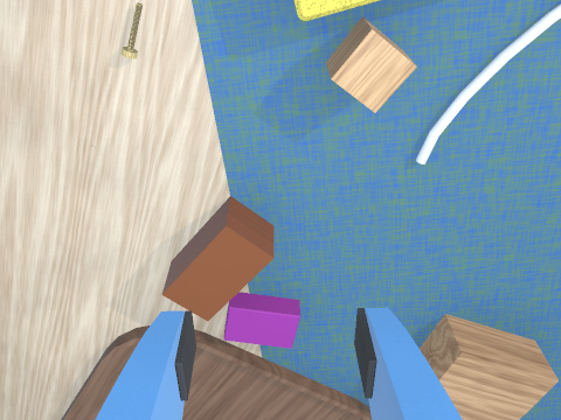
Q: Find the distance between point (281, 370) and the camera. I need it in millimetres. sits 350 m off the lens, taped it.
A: It looks closer to 348 mm, so I'd double-check that 350 m.
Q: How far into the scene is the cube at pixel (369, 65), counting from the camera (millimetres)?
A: 216 mm
